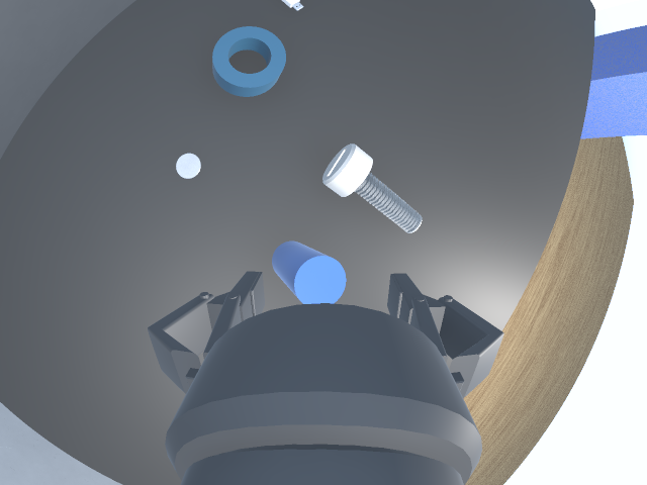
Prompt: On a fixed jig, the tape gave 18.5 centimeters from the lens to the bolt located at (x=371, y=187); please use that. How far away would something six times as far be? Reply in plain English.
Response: That would be 111 centimeters.

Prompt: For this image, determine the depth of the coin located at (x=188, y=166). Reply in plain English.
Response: It's 16.4 centimeters away.

